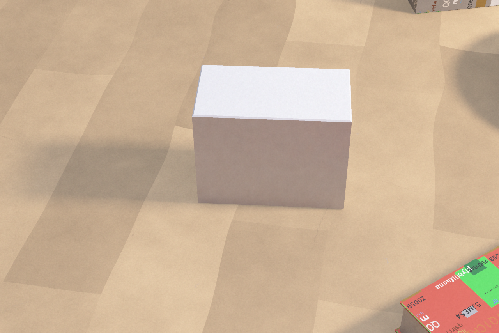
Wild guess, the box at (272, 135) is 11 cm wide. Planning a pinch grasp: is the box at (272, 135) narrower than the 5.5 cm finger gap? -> Nope
